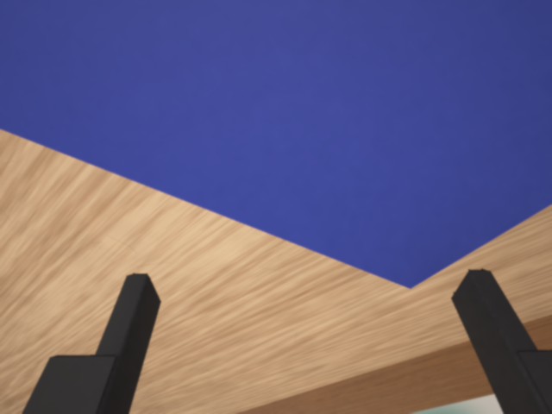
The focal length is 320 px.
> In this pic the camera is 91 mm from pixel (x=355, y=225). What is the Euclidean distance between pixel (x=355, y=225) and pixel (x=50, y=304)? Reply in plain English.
270 mm
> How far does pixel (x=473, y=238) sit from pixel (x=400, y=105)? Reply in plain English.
I get 55 mm.
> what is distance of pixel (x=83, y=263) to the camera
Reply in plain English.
That's 221 mm.
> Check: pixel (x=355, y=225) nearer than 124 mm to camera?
Yes
